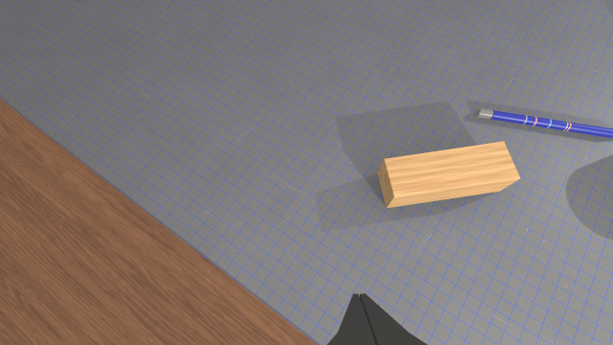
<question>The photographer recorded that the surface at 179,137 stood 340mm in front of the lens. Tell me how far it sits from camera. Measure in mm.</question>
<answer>340mm</answer>
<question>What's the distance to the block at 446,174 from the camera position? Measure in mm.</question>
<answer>About 270mm</answer>
